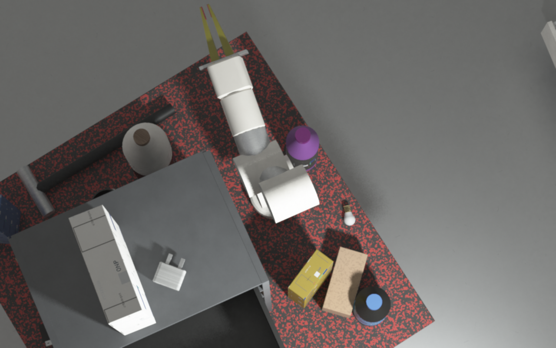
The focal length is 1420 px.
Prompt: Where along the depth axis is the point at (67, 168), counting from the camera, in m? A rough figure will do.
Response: Somewhere near 2.9 m.

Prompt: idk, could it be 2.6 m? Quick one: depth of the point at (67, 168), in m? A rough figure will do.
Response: Its depth is about 2.9 m.

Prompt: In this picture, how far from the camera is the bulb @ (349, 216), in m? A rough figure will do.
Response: Close to 2.9 m.

